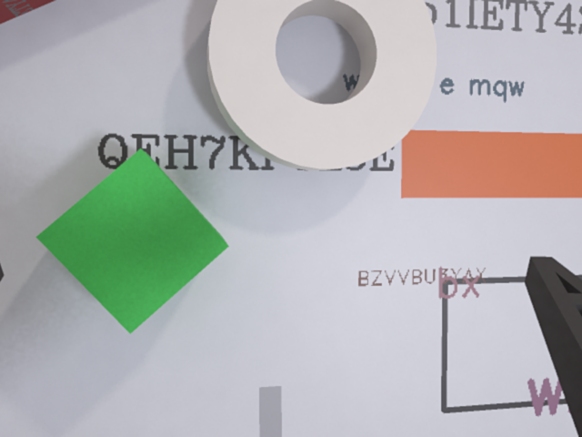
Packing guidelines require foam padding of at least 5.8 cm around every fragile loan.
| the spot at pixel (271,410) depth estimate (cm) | 21.5 |
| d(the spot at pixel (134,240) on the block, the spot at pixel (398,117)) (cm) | 8.9 |
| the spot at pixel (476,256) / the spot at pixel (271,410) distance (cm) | 9.1 |
